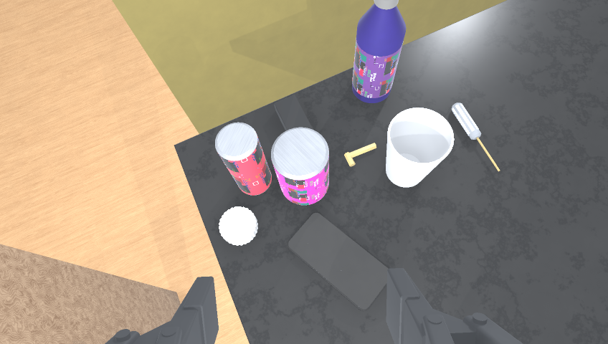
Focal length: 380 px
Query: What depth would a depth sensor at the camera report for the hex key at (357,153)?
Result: 59 cm.
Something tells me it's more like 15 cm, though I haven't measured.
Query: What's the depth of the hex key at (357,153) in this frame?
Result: 59 cm.
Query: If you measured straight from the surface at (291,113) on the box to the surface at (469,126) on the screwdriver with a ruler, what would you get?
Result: 27.5 cm.
